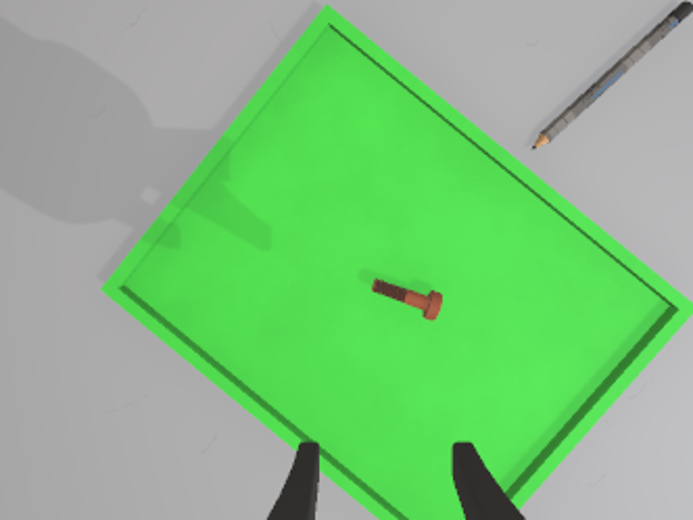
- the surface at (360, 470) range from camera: 0.278 m.
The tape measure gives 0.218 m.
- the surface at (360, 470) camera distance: 0.218 m.
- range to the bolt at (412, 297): 0.196 m.
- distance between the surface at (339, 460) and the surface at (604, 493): 0.115 m.
